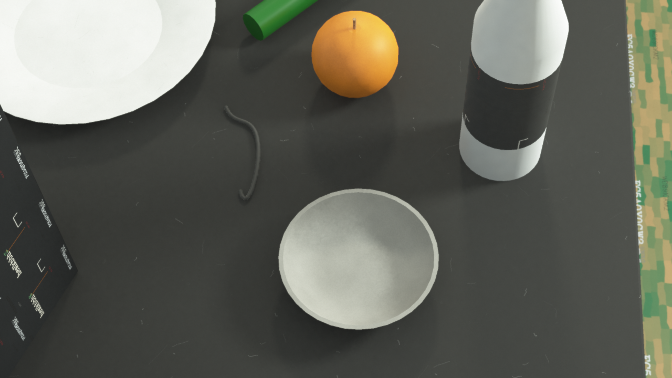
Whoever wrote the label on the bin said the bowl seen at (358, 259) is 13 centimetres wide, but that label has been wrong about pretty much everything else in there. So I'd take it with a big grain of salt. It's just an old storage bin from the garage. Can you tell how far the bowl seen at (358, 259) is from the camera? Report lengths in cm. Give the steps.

True size ≈ 10.8 cm
Edge pixels: (278, 254), (438, 264)
Size in the image = sqrt((438 - 278)^2 + (264 - 254)^2) = 160 px
Focal length ≈ 1120 px
Depth = focal length * true size / size in the image = 1120 * 10.8 / 160 = 75.6 cm
